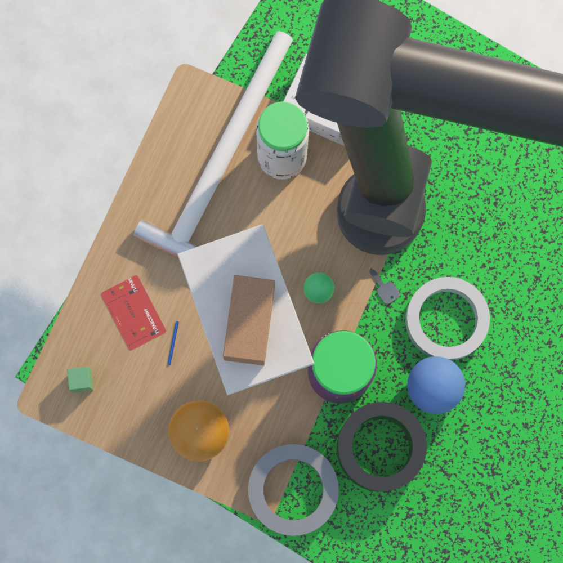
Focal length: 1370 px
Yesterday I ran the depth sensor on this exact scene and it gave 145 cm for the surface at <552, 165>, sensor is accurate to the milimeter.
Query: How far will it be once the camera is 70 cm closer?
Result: 75 cm.
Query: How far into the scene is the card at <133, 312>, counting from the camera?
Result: Roughly 142 cm.
